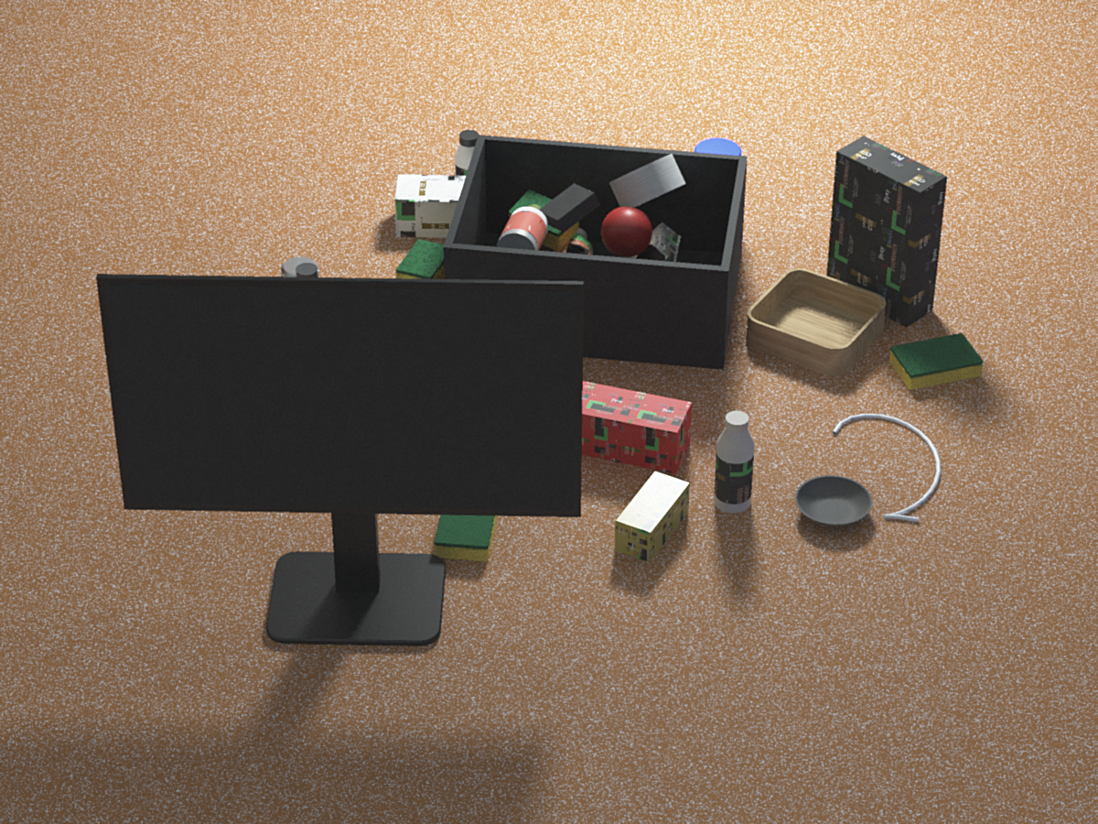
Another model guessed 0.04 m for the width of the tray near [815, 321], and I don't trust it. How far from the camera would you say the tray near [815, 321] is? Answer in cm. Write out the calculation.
Real span ≈ 17.9 cm
Endpoints: (757, 301), (873, 342)
Span in the image = √((873 - 757)² + (342 - 301)²) = 123 px
Focal length ≈ 2700 px
Depth = focal length × real span / span in the image = 2700 × 17.9 / 123 = 392.9 cm
